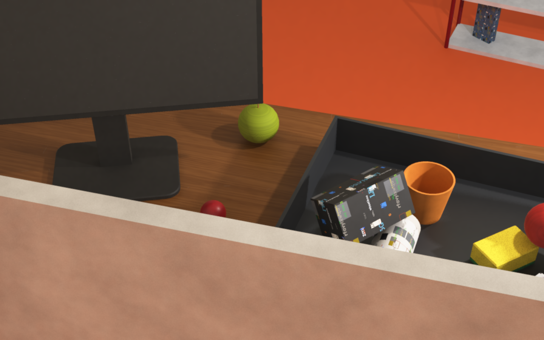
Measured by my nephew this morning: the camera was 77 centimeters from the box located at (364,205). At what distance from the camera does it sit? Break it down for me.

Depth = 77.0 cm (as stated)
Answer: 77.0 cm
